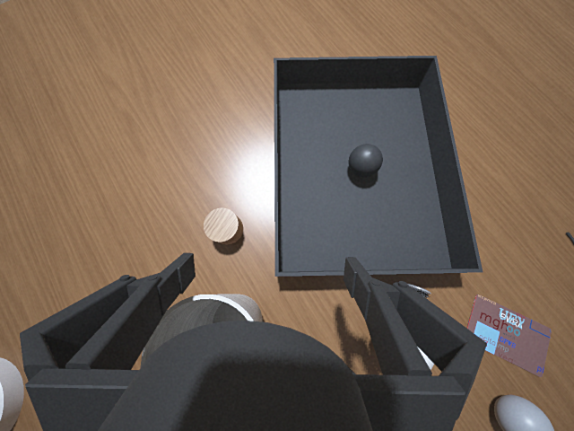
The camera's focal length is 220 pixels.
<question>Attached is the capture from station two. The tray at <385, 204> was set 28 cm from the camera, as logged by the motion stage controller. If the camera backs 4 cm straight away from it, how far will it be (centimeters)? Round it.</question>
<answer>32</answer>
